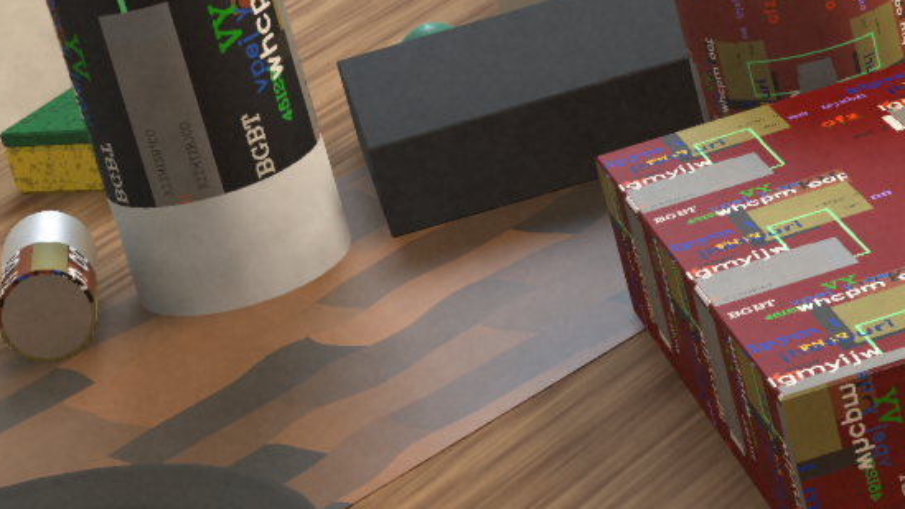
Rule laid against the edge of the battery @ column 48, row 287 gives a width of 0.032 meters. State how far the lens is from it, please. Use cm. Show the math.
Real span ~ 3.2 cm (as stated)
Edges: (0, 286), (96, 286)
Apparent span = 96 - 0 = 96 px
Focal length ~ 3020 px
Depth = focal length * real span / apparent span = 3020 * 3.2 / 96 = 100.7 cm
